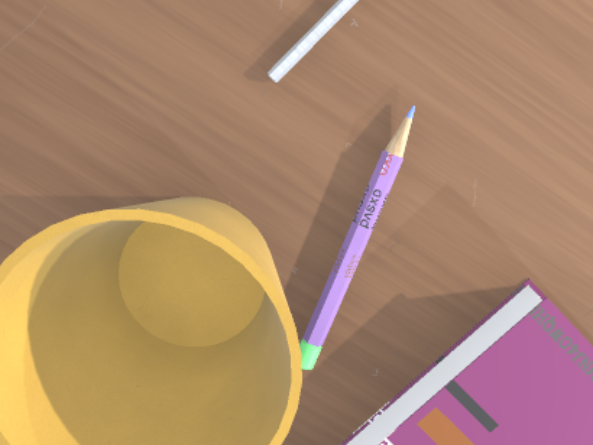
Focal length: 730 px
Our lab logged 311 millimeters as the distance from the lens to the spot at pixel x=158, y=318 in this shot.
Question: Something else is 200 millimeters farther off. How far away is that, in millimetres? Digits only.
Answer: 511

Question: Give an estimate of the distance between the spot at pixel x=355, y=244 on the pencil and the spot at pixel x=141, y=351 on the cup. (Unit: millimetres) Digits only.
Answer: 97

